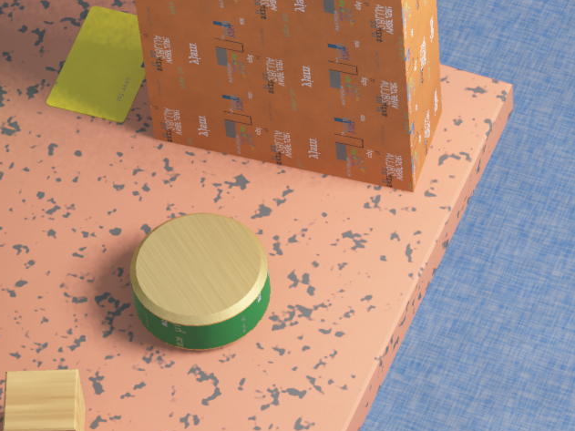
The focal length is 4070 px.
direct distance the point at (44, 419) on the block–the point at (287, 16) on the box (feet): 0.9
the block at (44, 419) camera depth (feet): 7.9
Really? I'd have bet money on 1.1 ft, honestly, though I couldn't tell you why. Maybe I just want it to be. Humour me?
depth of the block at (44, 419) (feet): 7.9
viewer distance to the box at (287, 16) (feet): 8
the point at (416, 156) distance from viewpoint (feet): 8.4
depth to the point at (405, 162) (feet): 8.3
